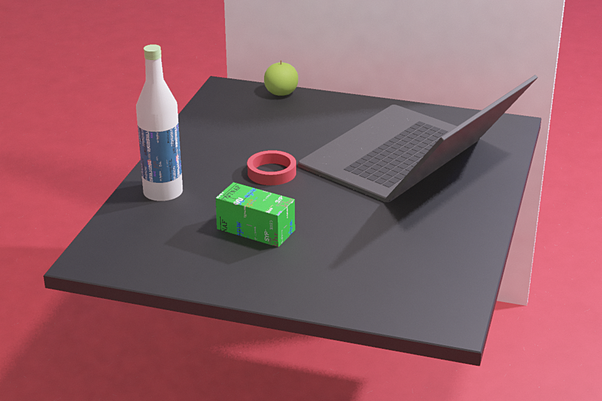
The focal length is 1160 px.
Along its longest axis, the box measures 0.15 meters.
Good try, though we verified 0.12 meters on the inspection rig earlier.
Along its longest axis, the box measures 0.12 meters.
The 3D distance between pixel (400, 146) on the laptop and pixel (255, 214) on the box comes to 0.36 meters.
